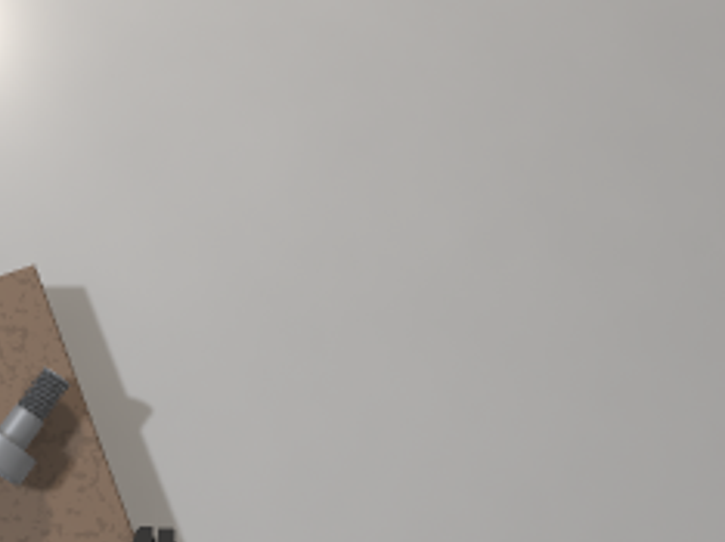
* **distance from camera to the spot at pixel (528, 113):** 35cm
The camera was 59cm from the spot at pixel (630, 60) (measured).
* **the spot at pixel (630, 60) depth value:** 59cm
